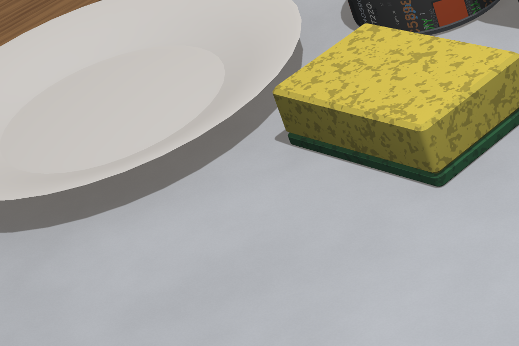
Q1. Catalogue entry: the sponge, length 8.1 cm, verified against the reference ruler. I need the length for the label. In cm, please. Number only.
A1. 8.1

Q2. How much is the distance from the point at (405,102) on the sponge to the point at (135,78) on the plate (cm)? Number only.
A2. 15.9

